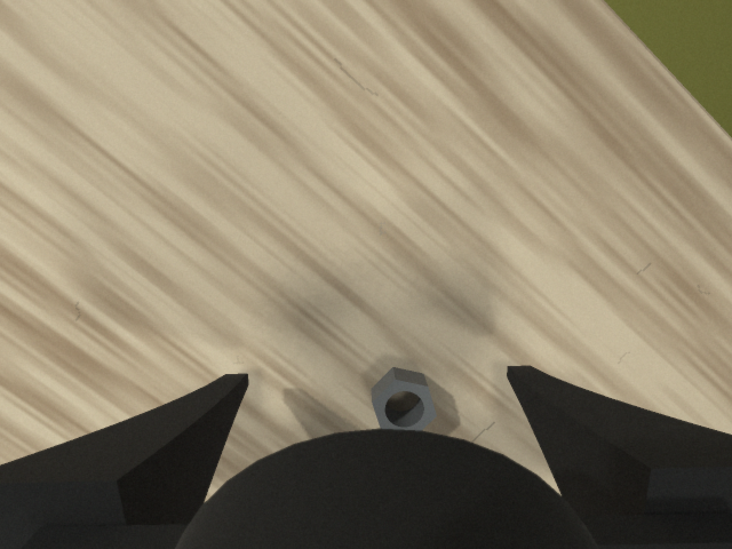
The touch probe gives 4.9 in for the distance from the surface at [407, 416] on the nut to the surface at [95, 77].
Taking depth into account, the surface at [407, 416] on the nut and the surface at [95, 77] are 4.9 in apart.
